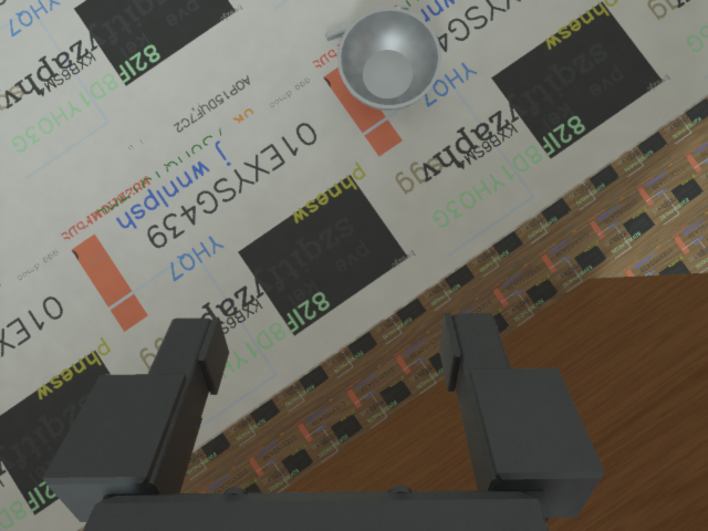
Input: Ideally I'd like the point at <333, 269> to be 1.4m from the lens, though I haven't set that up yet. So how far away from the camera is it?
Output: 0.411m
